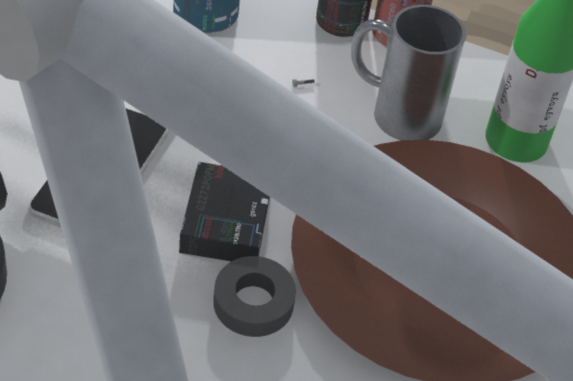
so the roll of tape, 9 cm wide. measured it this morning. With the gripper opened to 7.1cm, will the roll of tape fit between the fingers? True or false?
False
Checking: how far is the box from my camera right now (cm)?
Roughly 139.1cm
